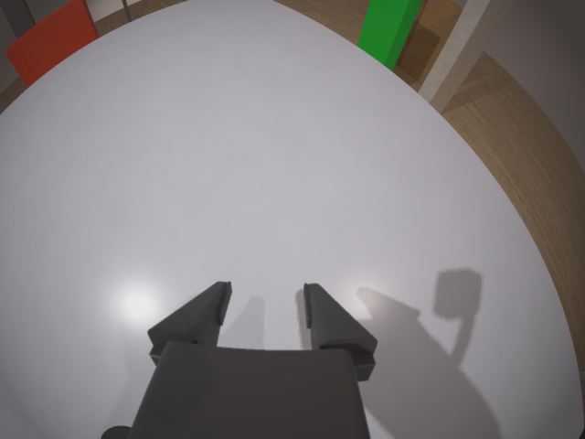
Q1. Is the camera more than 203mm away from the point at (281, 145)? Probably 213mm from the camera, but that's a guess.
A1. Yes.

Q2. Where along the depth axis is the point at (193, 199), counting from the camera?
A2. About 223mm.

